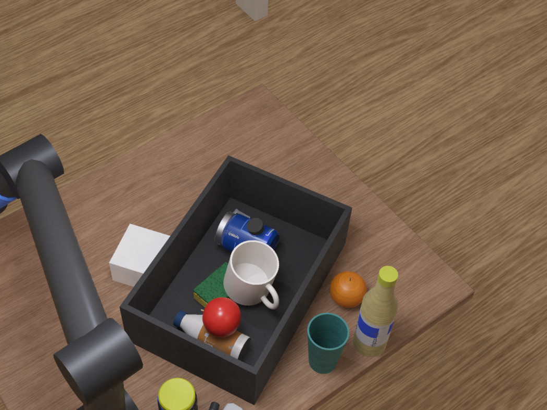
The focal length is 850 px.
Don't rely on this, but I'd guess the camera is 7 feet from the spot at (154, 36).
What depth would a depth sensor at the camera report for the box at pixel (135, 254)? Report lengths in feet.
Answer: approximately 5 feet
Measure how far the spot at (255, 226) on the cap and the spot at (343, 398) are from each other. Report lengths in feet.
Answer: approximately 3 feet
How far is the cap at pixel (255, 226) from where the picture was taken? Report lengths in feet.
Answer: approximately 5 feet
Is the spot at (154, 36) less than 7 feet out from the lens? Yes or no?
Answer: no
